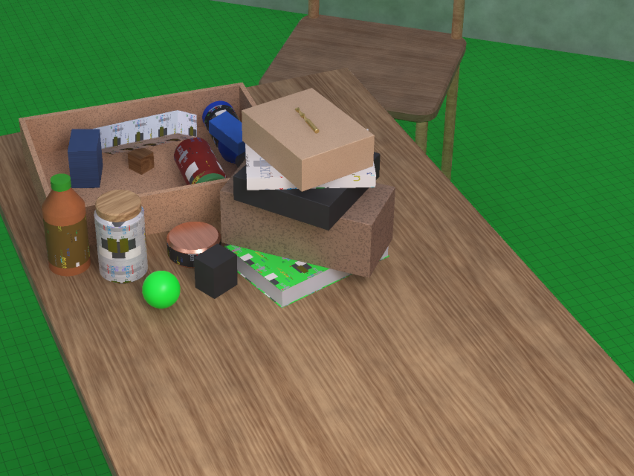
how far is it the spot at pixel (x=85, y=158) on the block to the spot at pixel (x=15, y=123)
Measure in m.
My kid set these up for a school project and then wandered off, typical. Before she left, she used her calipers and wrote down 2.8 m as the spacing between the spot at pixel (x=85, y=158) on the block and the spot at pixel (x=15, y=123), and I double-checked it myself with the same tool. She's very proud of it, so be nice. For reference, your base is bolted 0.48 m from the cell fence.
2.8 m
